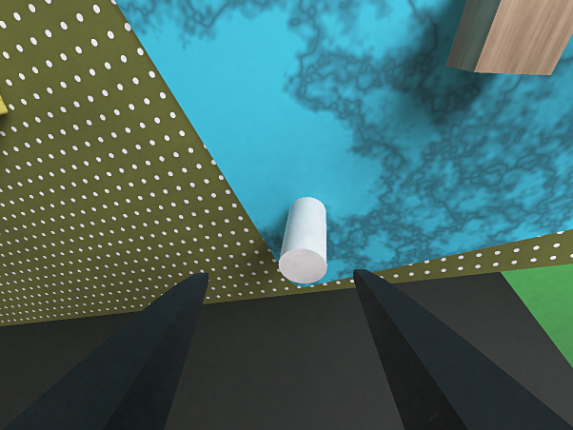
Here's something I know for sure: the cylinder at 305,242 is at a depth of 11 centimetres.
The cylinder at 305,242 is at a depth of 11 centimetres.
